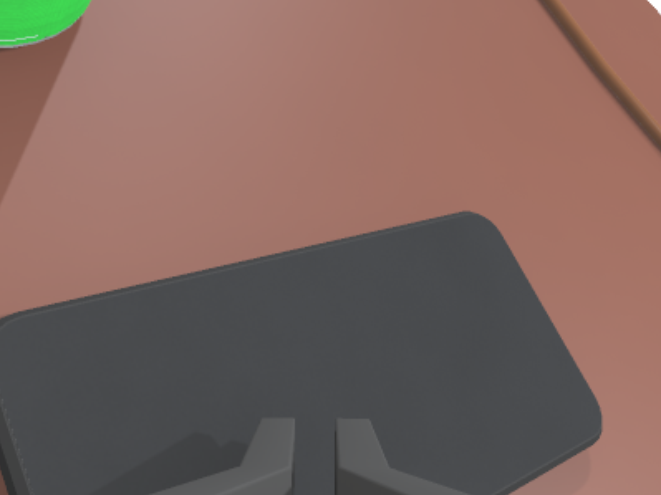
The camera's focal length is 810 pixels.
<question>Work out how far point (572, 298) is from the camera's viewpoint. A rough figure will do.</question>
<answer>approx. 24 centimetres</answer>
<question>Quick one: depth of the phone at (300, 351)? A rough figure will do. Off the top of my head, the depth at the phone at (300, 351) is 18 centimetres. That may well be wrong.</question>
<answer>approx. 17 centimetres</answer>
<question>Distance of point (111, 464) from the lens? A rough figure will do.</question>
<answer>approx. 14 centimetres</answer>
